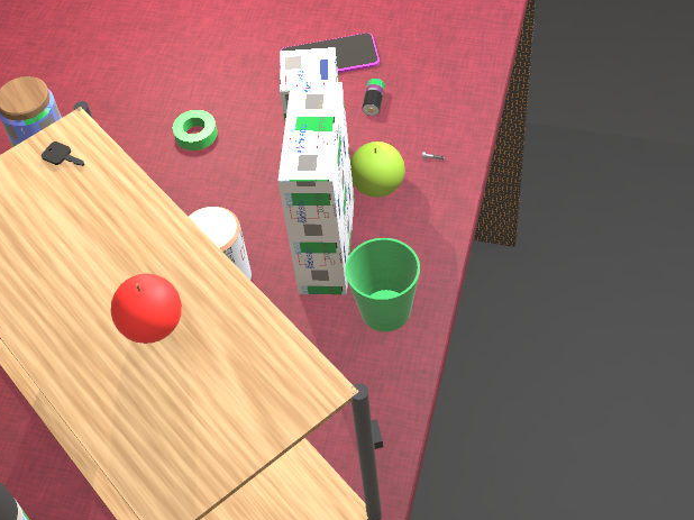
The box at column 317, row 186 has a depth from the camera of 1.283 m.
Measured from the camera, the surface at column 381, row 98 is 1.628 m away.
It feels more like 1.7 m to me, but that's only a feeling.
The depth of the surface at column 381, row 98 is 1.628 m.
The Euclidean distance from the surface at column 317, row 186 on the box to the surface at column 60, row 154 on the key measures 0.283 m.
